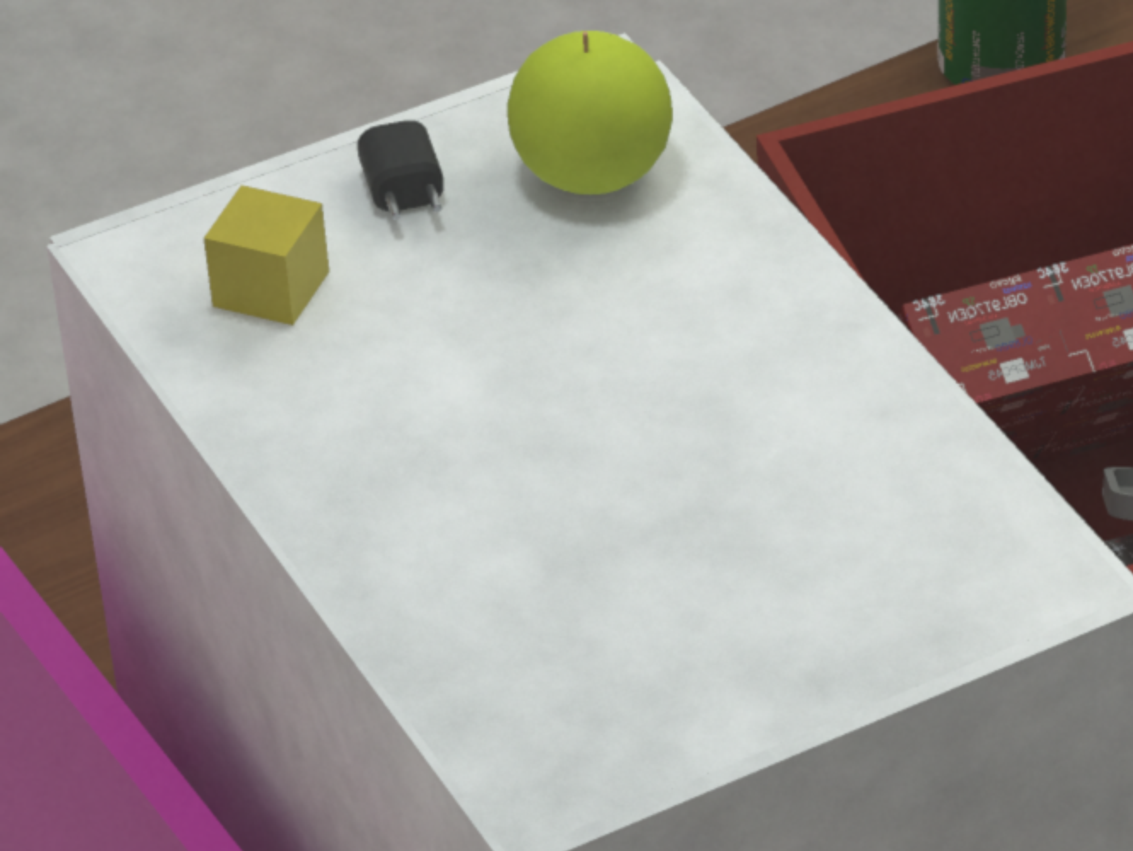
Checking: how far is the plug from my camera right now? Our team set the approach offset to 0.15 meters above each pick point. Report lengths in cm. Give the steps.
Physical size: about 3.3 cm
Opposite edges: (366, 182), (436, 159)
Apparent size = sqrt((436 - 366)^2 + (182 - 159)^2) = 74 px
Focal length: about 4930 px
Depth = focal length * physical size / apparent size = 4930 * 3.3 / 74 = 219.9 cm
